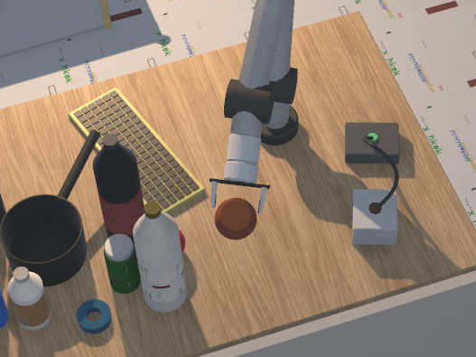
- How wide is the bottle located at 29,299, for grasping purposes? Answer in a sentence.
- The bottle located at 29,299 measures 0.07 m across.
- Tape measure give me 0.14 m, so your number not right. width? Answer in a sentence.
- In reality, the bottle located at 29,299 is 0.14 m wide.
